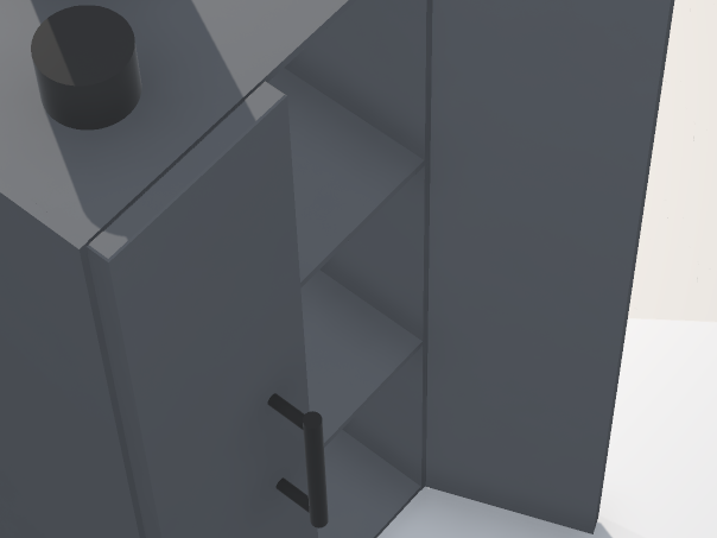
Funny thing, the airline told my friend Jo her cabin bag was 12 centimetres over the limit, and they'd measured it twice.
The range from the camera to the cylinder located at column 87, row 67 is 106.5 centimetres.
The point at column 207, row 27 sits 112 centimetres from the camera.
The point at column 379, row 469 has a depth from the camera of 164.8 centimetres.
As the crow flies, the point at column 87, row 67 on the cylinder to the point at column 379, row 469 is 64.4 centimetres.
